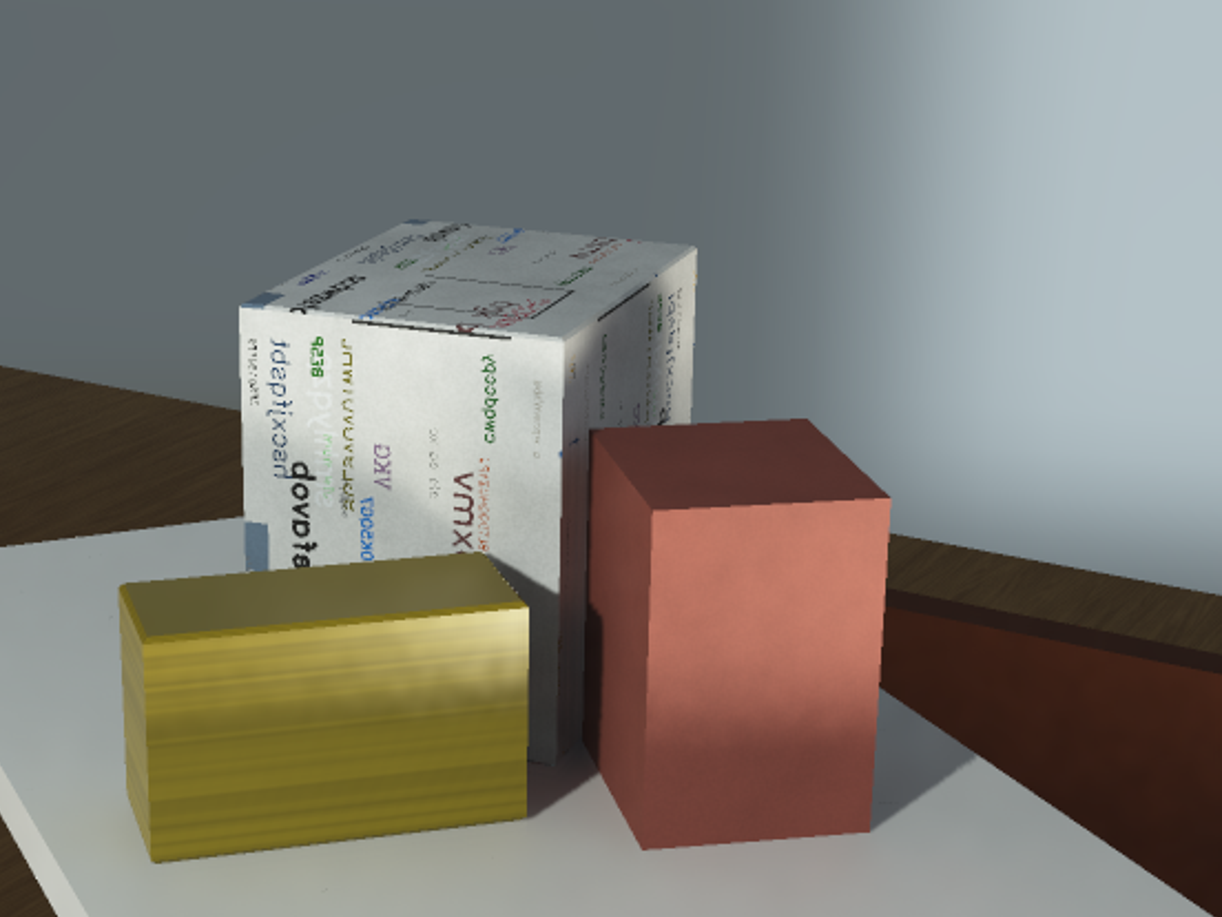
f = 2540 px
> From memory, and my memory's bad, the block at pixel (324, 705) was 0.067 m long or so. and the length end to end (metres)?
0.084 m
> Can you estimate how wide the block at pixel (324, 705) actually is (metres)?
0.057 m
